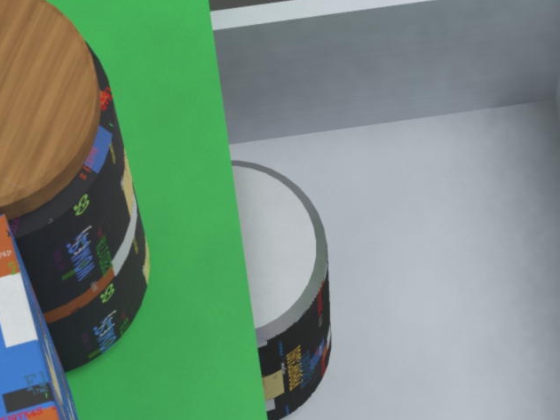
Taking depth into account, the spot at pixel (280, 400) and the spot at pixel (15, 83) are 285 mm apart.
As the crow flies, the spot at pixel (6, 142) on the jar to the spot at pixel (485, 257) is 351 mm.
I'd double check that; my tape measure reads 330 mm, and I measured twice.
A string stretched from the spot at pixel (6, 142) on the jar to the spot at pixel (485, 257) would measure 330 mm.
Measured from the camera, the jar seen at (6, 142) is 653 mm away.
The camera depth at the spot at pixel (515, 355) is 928 mm.
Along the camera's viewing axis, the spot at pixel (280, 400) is 896 mm out.
